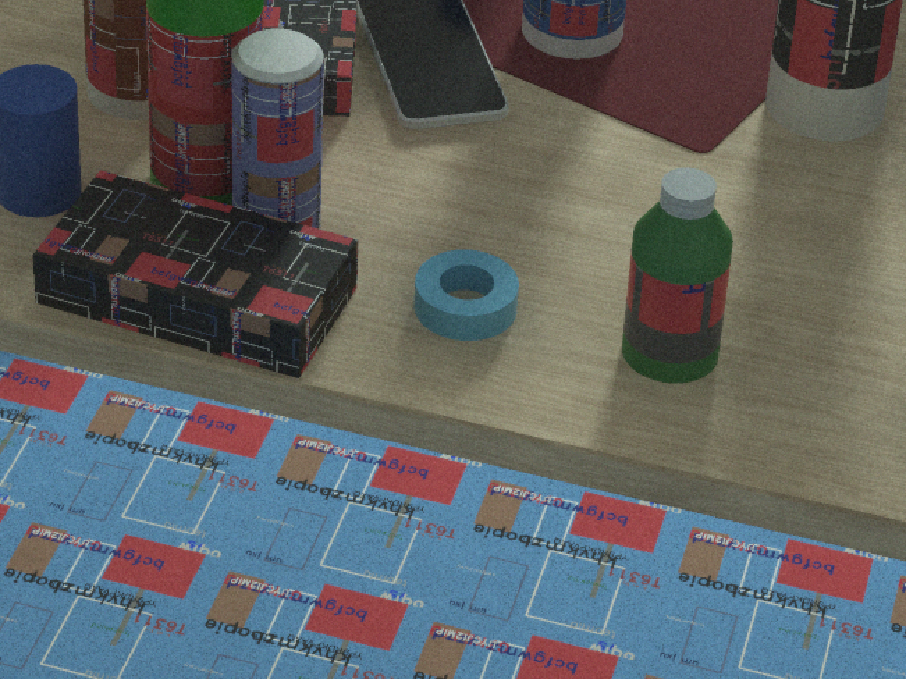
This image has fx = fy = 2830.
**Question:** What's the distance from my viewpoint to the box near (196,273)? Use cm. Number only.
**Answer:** 162

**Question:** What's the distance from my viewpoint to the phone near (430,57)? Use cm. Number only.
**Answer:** 185

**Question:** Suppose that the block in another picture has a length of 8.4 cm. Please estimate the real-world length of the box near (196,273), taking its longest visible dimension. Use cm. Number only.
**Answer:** 17

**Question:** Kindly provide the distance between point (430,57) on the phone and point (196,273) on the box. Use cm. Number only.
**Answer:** 30

